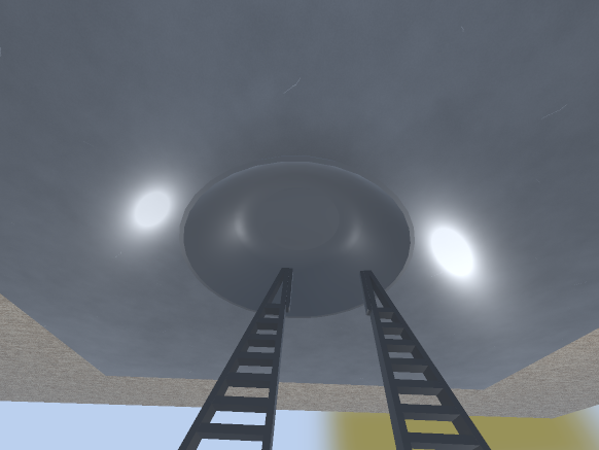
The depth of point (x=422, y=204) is 21.5 cm.
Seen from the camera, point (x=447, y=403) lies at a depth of 8 cm.
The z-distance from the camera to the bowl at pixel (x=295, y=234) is 23.6 cm.
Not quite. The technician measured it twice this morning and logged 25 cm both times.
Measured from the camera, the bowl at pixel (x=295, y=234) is 25 cm away.
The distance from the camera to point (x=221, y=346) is 43.8 cm.
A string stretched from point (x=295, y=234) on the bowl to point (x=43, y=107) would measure 21.2 cm.
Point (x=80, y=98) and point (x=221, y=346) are 40.2 cm apart.
